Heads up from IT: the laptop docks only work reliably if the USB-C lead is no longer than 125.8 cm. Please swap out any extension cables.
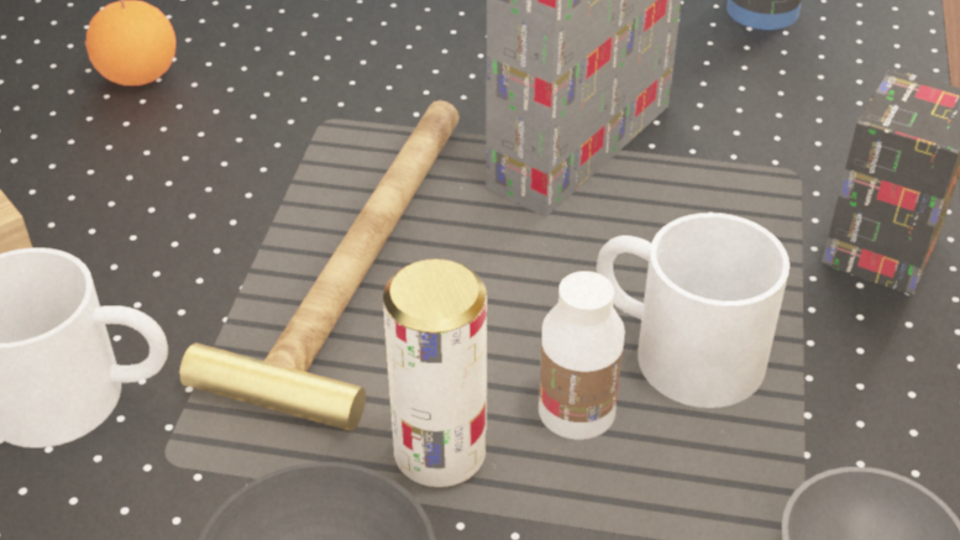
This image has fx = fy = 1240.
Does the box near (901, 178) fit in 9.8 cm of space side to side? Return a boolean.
True
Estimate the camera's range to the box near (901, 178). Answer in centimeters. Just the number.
77.5
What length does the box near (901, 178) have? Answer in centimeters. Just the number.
13.6
